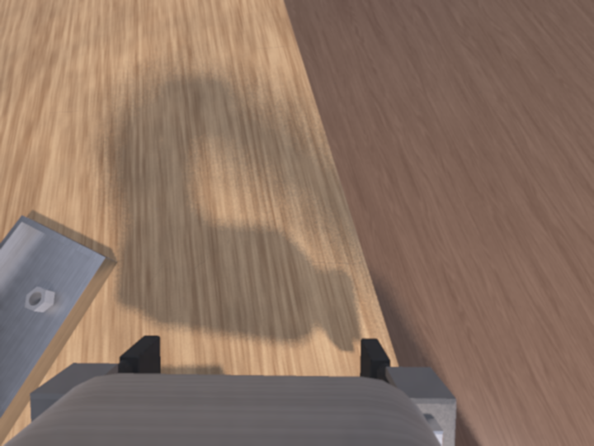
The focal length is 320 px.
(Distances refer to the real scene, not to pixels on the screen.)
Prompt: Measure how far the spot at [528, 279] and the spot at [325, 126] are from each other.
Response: Estimated: 702 mm.

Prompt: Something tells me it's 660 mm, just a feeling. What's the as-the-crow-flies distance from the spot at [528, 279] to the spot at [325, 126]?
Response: That's roughly 702 mm.

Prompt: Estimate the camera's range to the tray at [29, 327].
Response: 194 mm from the camera.

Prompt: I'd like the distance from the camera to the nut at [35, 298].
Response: About 198 mm.

